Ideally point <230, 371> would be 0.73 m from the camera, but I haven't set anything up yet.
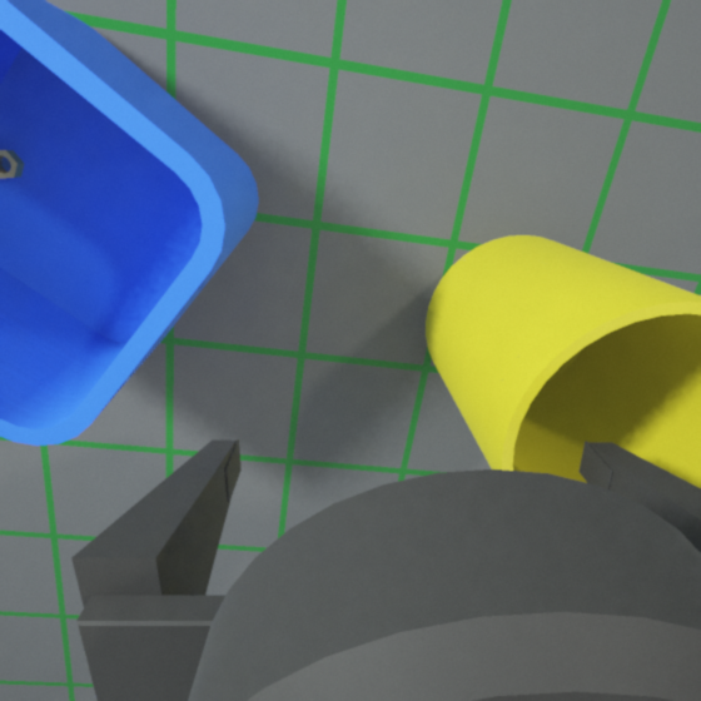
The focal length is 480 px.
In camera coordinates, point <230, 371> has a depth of 0.225 m.
